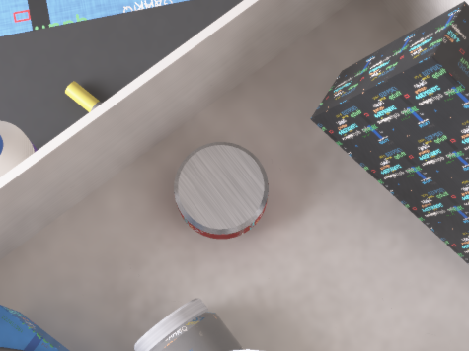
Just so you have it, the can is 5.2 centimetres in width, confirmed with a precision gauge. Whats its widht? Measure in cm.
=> 5.2 centimetres
